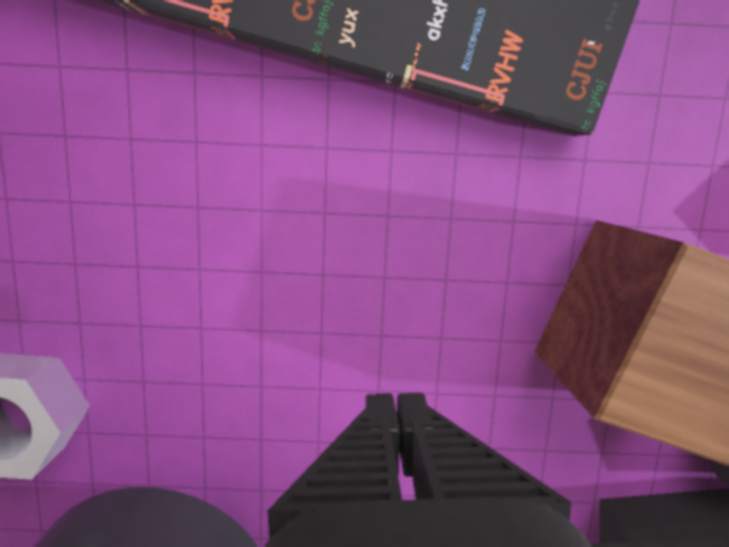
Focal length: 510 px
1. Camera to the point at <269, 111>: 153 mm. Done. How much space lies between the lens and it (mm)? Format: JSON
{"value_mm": 153}
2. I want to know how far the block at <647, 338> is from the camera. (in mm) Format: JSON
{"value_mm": 120}
